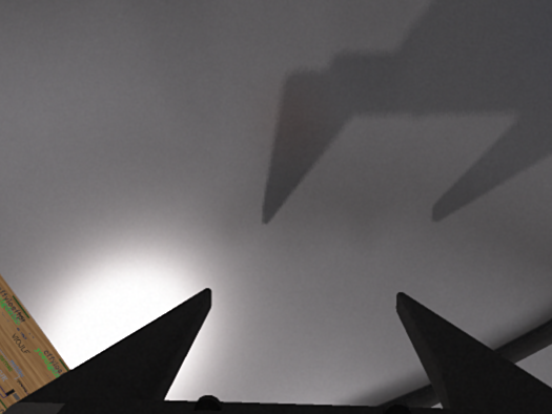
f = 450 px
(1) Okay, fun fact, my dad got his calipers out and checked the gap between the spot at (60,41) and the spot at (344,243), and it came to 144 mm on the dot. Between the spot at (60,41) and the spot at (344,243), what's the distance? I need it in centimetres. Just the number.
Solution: 14.4
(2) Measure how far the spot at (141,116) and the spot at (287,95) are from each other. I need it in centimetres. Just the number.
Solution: 6.1
